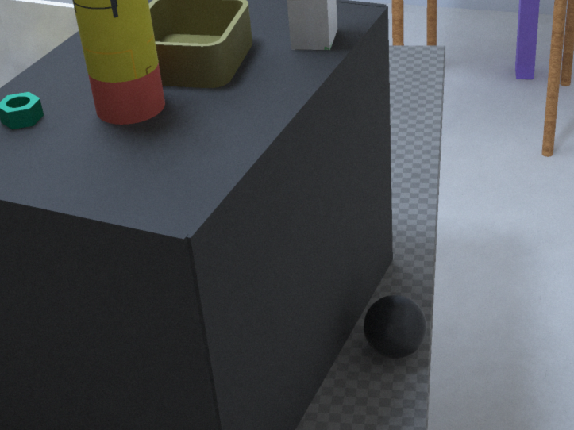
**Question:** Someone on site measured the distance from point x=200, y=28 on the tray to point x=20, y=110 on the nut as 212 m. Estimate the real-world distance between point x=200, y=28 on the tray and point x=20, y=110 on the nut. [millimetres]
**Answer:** It looks closer to 212 millimetres, so I'd double-check that 212 m.

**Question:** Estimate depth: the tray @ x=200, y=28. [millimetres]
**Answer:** 983 millimetres

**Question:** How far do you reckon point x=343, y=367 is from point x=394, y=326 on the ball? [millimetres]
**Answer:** 78 millimetres

